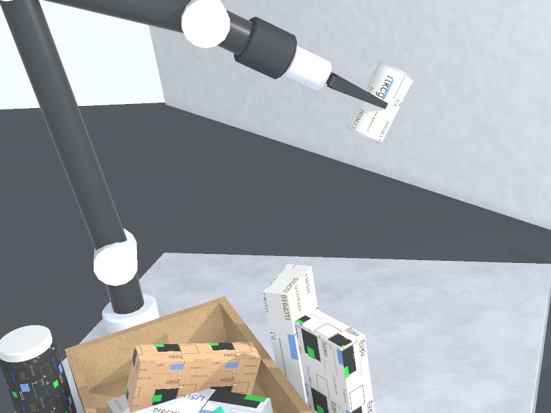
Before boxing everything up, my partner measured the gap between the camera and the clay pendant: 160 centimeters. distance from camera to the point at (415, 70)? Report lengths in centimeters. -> 388.2
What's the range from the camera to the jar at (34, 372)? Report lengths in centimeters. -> 120.1
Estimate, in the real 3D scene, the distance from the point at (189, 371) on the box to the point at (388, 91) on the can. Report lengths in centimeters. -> 55.4
